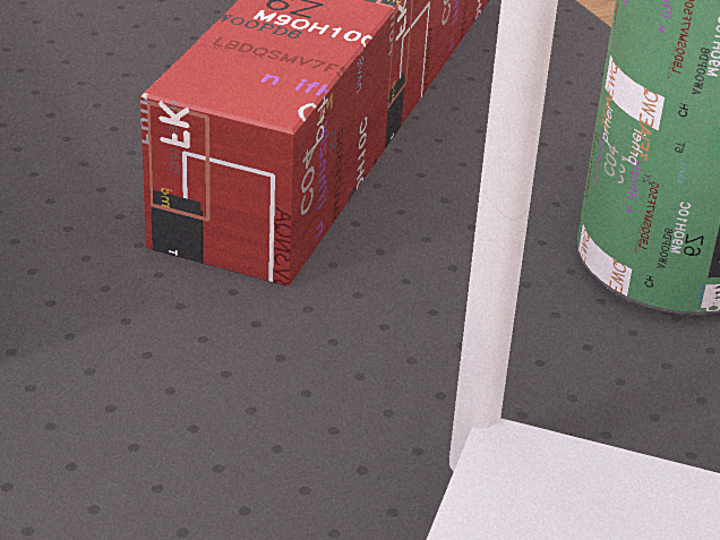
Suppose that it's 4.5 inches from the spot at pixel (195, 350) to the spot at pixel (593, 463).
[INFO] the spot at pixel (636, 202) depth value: 16.3 inches
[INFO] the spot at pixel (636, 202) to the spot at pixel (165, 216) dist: 5.2 inches
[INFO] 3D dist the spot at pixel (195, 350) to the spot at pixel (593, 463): 4.5 inches
